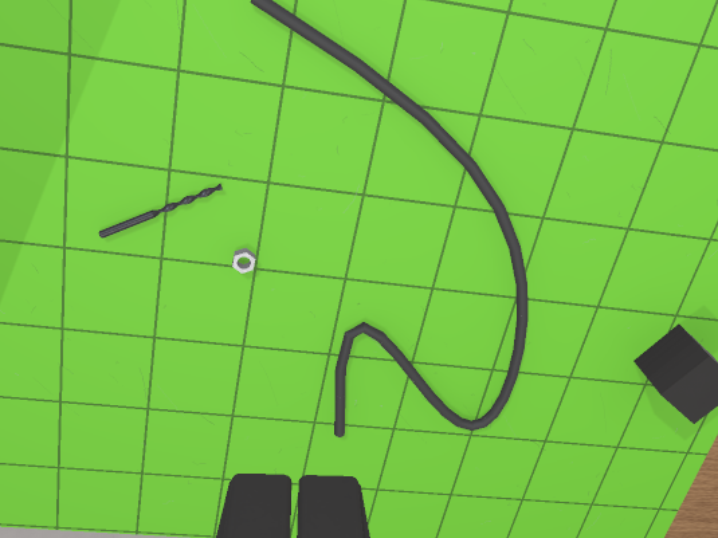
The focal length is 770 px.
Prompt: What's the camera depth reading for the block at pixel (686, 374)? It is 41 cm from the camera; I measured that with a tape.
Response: 41 cm

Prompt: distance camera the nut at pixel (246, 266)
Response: 37.7 cm

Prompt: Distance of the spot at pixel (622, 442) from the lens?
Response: 46.9 cm

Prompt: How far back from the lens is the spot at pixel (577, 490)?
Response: 48.3 cm

